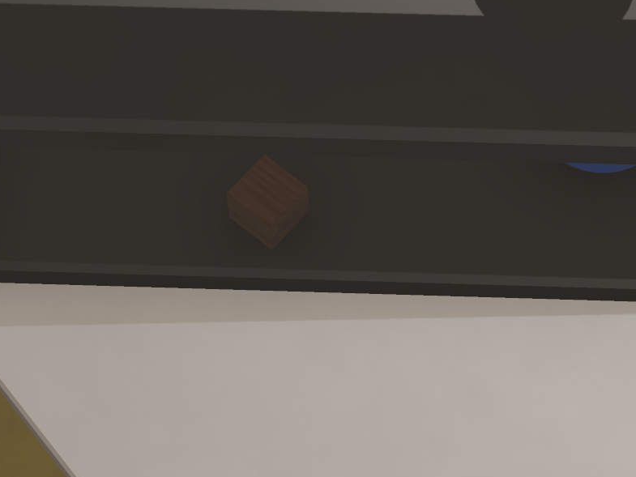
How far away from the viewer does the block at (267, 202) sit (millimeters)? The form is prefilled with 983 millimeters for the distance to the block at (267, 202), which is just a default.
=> The camera is separated from the block at (267, 202) by 813 millimetres.
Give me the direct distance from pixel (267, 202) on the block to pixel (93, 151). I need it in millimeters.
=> The straight-line distance between pixel (267, 202) on the block and pixel (93, 151) is 106 millimetres.
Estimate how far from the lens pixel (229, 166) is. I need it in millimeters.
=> Along the camera's viewing axis, pixel (229, 166) is 854 millimetres out.
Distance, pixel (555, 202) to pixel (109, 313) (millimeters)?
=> The straight-line distance between pixel (555, 202) and pixel (109, 313) is 235 millimetres.
